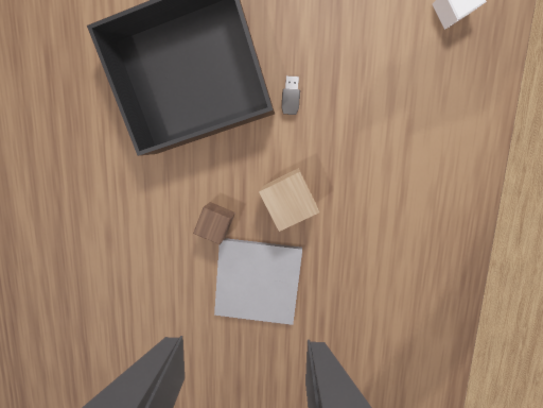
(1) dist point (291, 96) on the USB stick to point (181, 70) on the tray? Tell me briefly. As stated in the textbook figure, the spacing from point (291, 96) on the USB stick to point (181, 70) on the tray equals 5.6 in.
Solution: 5.6 in
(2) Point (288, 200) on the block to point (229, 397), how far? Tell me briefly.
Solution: Straight line: 13.5 in.
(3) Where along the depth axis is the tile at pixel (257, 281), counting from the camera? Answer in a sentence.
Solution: The camera is 17.3 in from the tile at pixel (257, 281).
